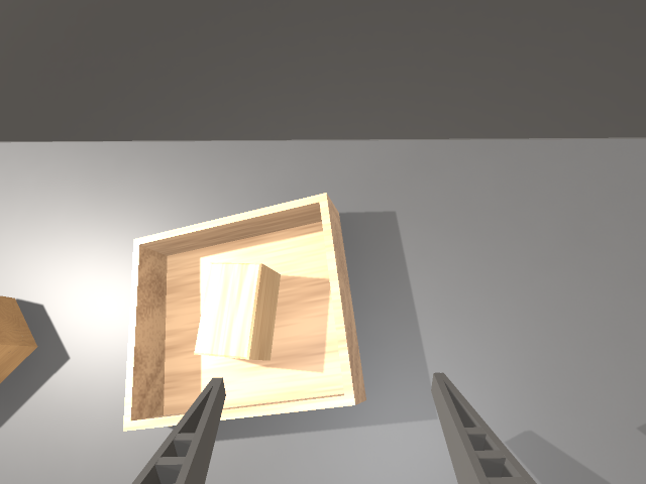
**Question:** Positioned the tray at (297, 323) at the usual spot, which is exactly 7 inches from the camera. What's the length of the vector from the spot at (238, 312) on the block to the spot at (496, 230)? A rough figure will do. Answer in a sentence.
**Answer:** I get 5 inches.

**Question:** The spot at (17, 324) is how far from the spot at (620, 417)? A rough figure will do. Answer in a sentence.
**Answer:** It comes to 12 inches.

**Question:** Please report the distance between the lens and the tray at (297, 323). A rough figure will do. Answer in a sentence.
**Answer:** The camera is 7 inches from the tray at (297, 323).

